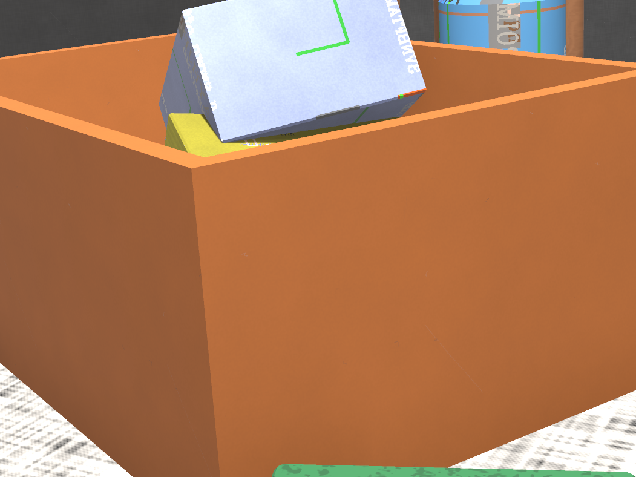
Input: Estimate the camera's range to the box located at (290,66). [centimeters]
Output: 42.6 cm
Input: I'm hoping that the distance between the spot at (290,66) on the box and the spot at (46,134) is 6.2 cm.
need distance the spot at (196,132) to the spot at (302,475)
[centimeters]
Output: 15.1 cm
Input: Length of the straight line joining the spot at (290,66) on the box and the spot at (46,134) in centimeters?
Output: 9.5 cm
